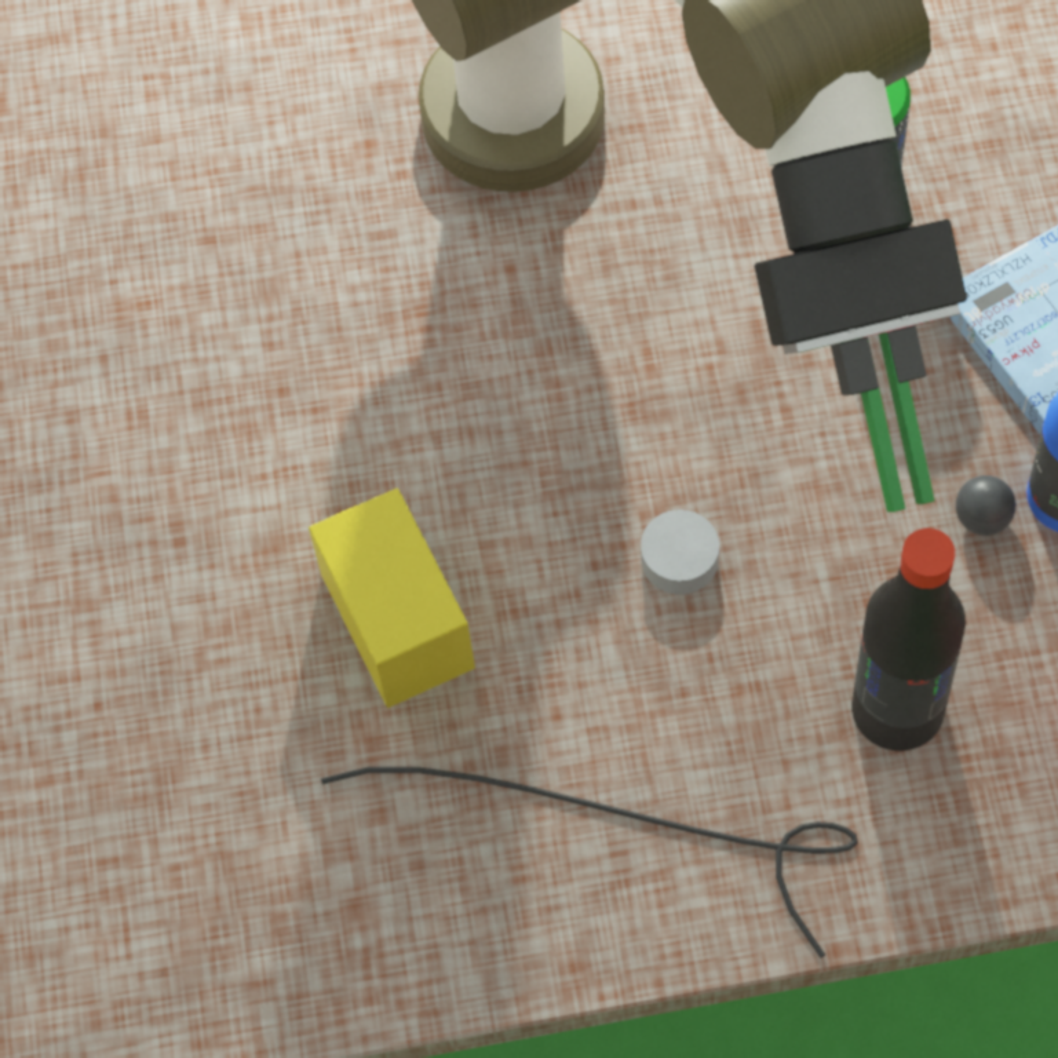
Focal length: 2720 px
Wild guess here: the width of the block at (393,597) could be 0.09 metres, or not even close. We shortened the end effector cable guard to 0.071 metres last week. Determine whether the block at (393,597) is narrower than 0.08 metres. yes
